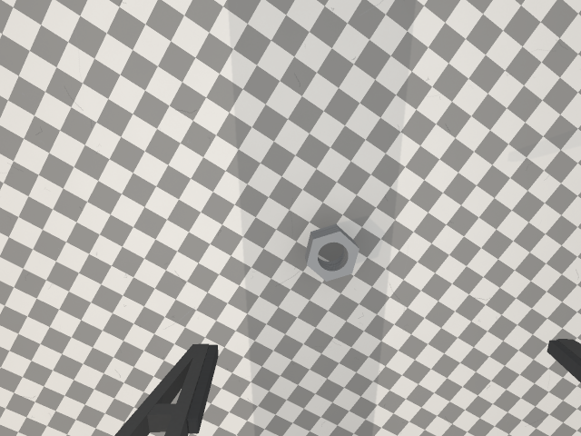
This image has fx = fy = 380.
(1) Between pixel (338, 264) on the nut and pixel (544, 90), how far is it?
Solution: 142 mm
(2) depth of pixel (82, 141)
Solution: 192 mm
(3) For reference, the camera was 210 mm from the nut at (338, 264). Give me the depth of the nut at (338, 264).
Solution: 210 mm
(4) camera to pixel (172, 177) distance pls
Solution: 200 mm
